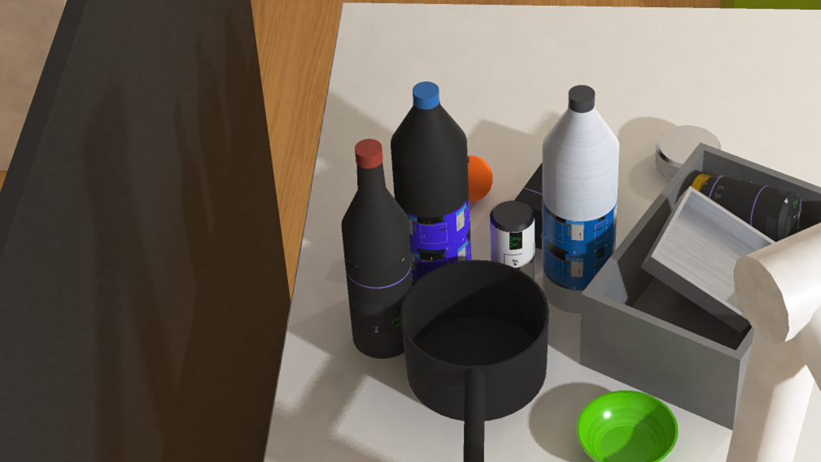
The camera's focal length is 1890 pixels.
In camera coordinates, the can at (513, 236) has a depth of 2.2 m.
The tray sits 2.2 m from the camera.
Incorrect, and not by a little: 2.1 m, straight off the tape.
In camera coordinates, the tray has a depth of 2.1 m.
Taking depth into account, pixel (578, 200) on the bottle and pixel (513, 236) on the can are 0.1 m apart.
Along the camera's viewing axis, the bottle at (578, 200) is 2.1 m out.
